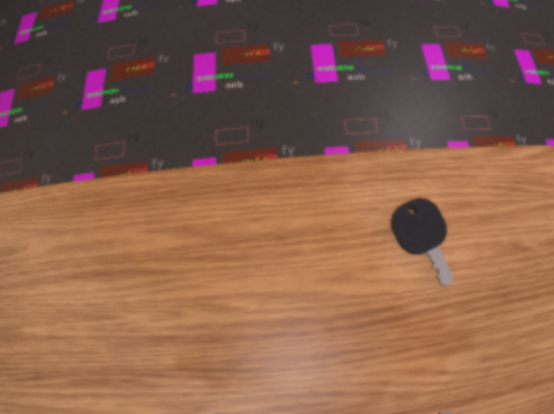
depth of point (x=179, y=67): 132 cm
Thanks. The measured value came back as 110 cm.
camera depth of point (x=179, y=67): 110 cm
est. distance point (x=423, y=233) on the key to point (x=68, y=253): 15 cm
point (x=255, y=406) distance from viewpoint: 15 cm
